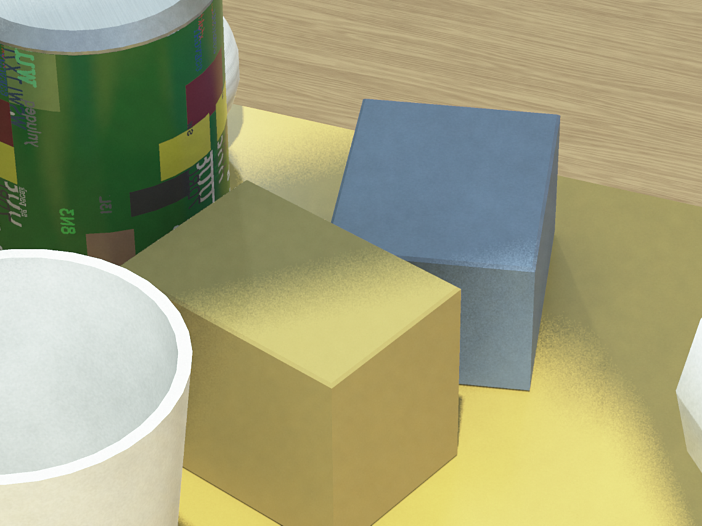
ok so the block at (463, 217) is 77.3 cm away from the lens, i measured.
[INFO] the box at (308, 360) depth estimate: 70.1 cm
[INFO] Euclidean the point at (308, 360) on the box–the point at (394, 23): 168 cm
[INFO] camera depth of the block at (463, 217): 77.3 cm
